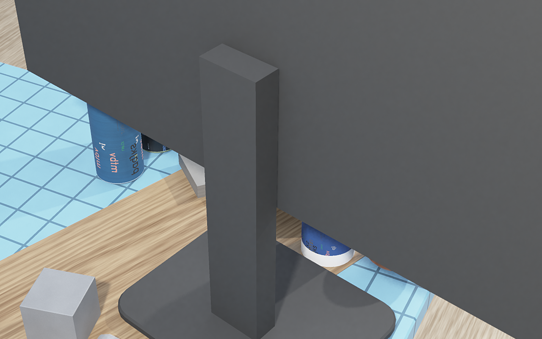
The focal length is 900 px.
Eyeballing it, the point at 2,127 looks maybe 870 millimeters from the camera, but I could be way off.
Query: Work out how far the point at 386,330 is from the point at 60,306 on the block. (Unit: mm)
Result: 288mm
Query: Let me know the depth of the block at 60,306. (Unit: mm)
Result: 772mm
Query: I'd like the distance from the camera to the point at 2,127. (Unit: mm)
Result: 1070mm
